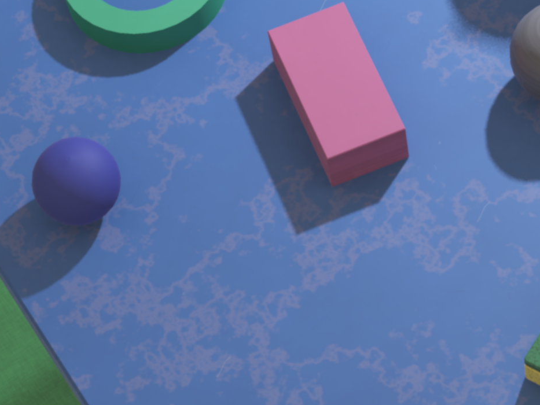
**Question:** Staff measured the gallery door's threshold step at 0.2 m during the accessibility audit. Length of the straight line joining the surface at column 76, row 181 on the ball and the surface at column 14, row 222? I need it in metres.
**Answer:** 0.07 m

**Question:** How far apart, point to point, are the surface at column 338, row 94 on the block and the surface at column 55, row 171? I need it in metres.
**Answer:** 0.19 m

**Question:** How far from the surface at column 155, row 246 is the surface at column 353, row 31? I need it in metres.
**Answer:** 0.19 m

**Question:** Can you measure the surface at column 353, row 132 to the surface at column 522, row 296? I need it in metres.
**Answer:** 0.15 m

